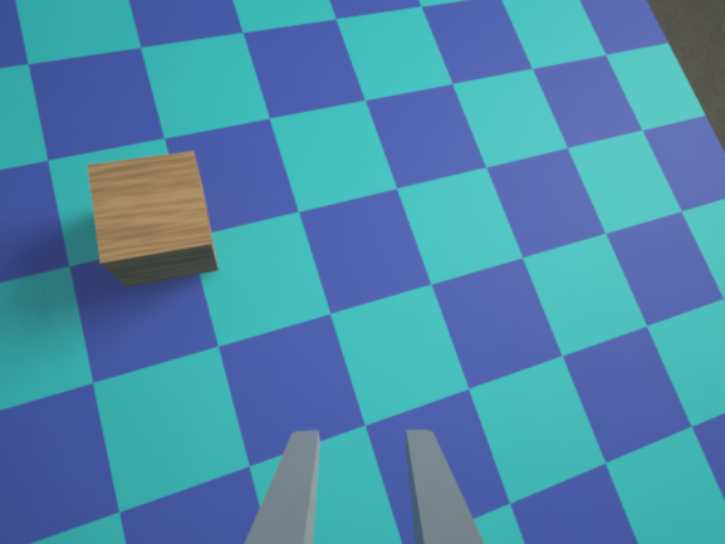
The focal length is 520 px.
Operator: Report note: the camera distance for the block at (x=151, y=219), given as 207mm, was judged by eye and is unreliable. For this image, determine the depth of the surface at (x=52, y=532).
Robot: Somewhere near 186mm.
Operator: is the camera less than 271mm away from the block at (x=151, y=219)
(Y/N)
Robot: Y.
